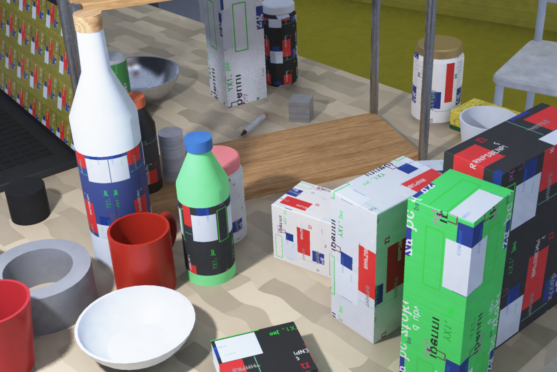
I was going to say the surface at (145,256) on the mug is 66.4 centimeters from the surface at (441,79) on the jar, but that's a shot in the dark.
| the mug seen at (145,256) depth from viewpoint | 86.5 centimeters |
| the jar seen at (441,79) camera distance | 121.3 centimeters |
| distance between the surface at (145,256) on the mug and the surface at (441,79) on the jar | 57.6 centimeters |
